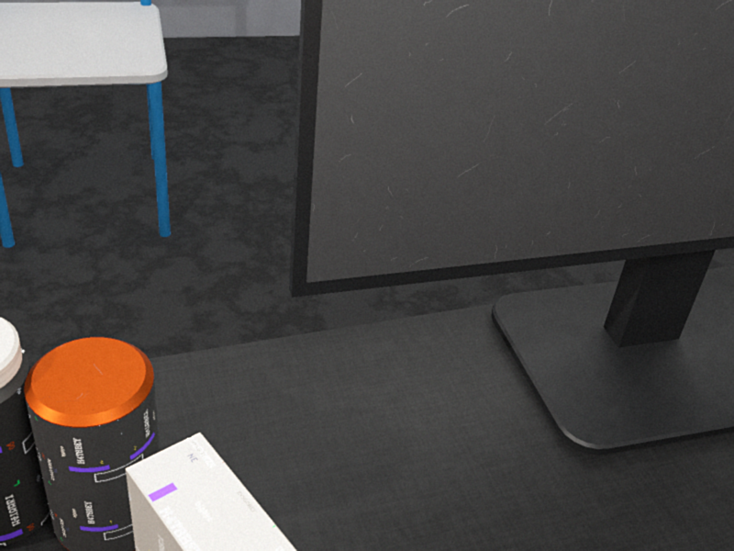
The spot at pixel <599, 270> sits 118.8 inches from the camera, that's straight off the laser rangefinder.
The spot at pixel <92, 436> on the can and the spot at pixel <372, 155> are 11 inches apart.
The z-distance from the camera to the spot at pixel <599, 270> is 118.8 inches.
